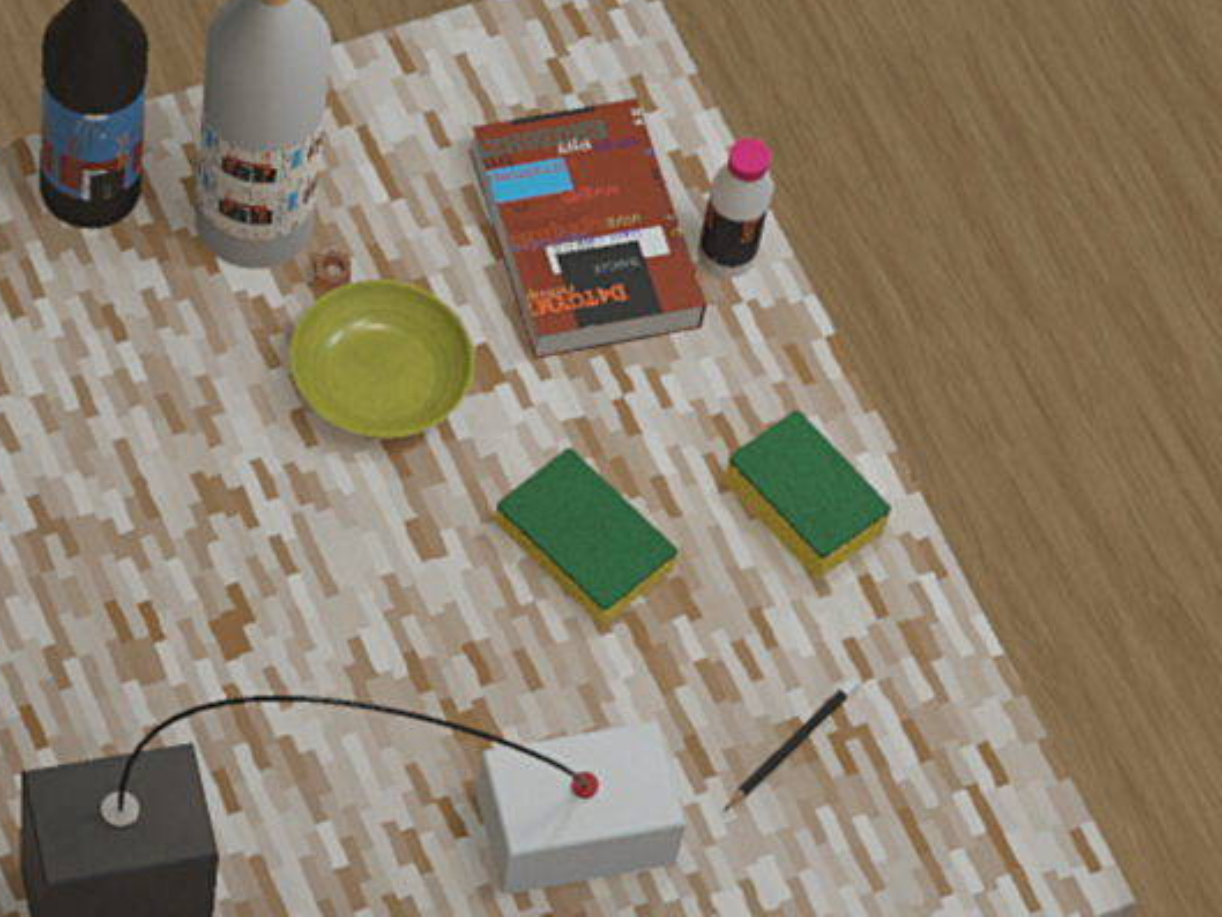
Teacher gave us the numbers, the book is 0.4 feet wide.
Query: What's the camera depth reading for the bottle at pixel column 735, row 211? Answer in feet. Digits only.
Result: 11.3
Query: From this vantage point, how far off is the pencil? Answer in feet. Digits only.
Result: 10.9
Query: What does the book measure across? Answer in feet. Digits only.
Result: 0.4
